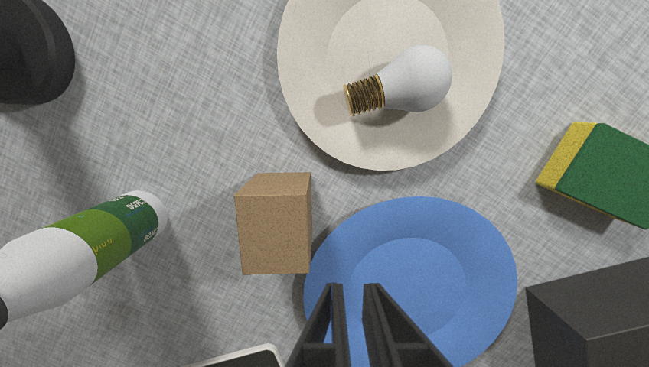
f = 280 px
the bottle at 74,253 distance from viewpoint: 17cm
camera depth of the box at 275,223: 19.3cm
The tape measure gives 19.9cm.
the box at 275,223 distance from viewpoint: 19.9cm
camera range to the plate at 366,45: 23.4cm
